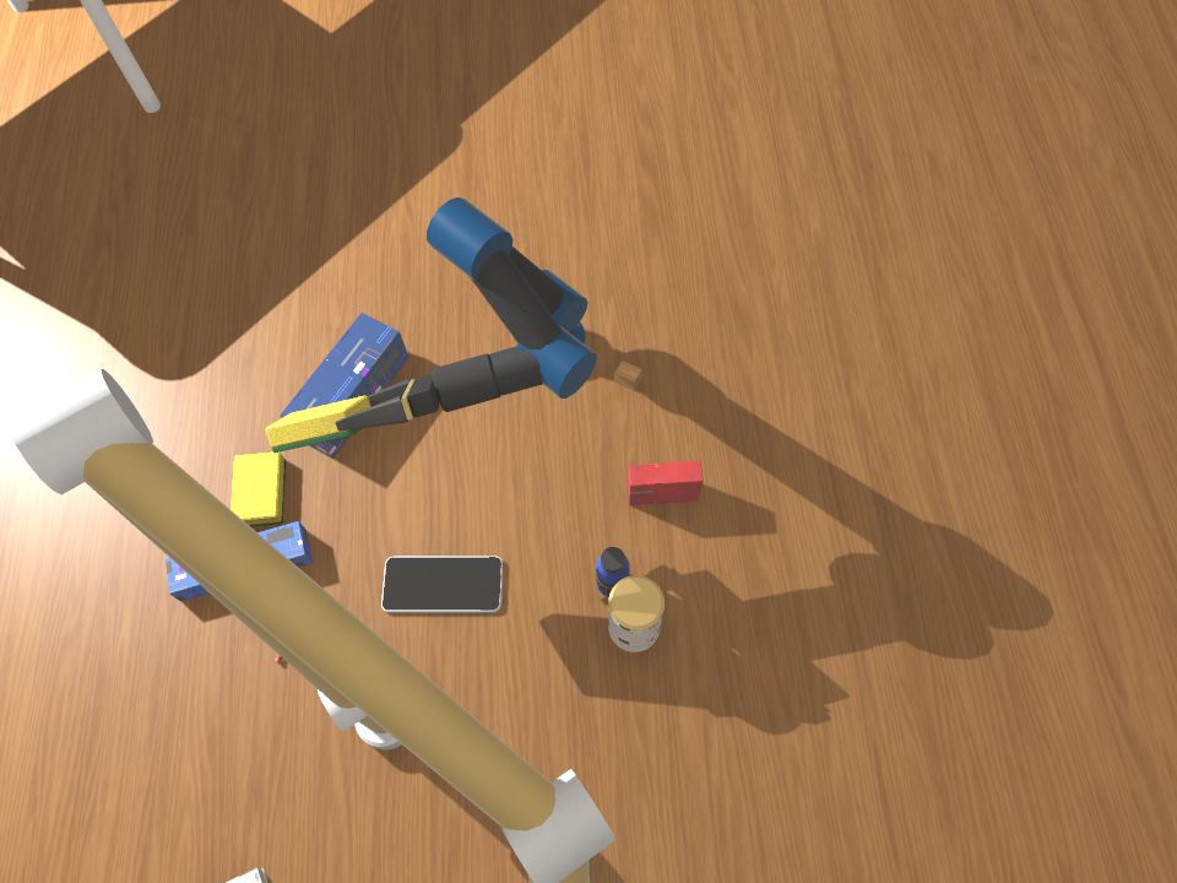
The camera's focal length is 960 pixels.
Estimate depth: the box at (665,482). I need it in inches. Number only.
49.1
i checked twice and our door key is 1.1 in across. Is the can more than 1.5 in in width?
Yes.
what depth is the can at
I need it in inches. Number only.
44.2
